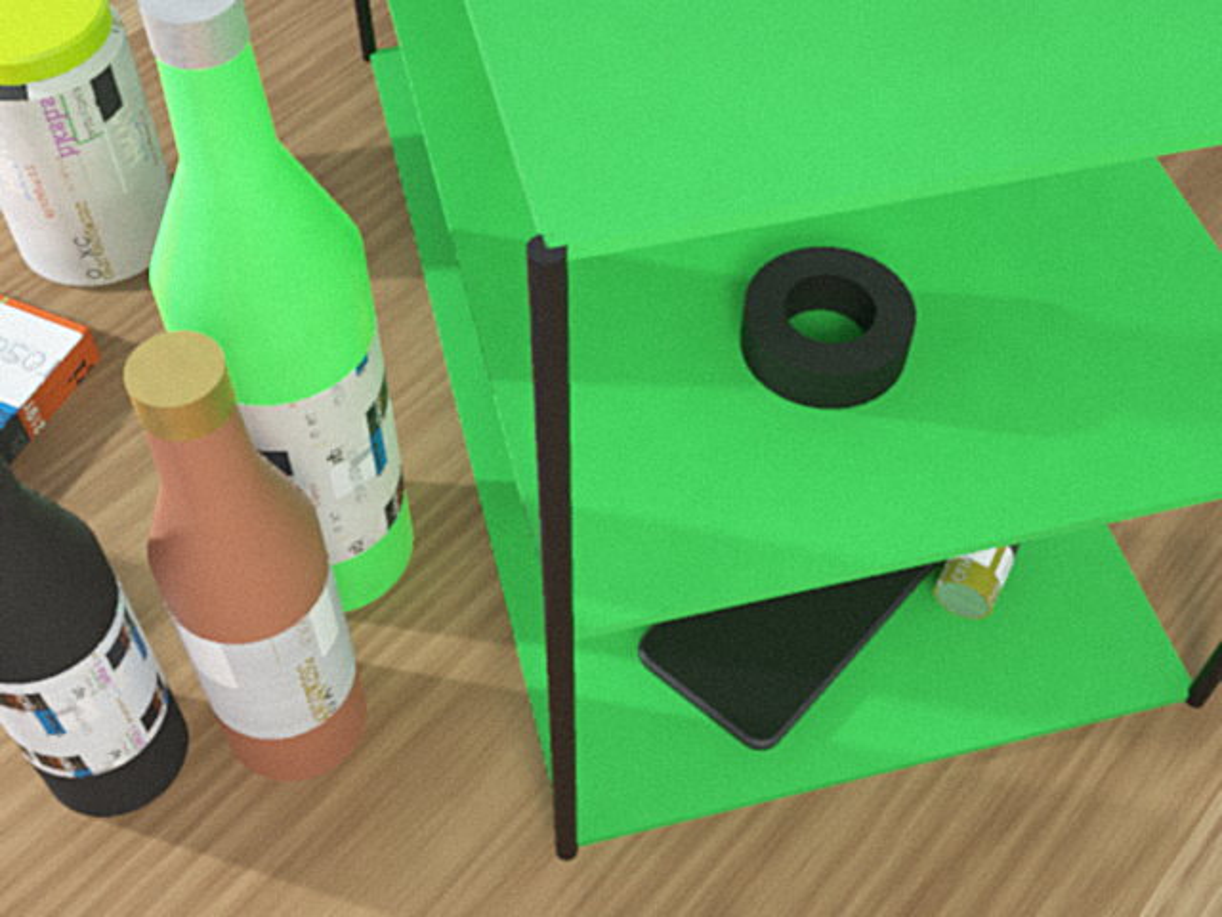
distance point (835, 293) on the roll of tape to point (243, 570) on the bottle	228 mm.
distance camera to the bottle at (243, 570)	498 mm.
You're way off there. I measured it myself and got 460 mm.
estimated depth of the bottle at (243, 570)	460 mm.
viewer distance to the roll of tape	492 mm.
